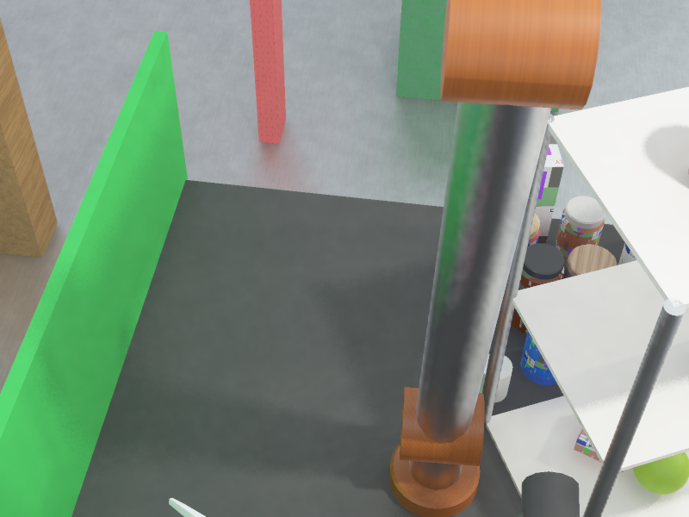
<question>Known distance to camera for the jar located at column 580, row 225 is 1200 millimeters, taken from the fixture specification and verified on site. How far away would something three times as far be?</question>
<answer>That would be 3600 millimeters.</answer>
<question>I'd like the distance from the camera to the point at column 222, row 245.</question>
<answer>1274 millimeters.</answer>
